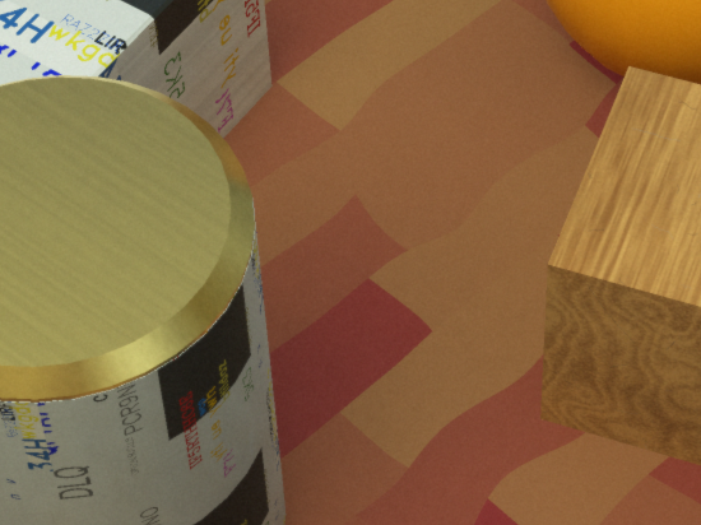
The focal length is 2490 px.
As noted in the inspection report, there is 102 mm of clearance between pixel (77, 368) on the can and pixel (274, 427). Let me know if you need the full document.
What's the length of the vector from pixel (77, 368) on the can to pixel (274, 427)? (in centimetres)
10.2 cm.
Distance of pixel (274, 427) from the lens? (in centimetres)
64.4 cm.
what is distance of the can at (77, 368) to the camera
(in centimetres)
55.2 cm.
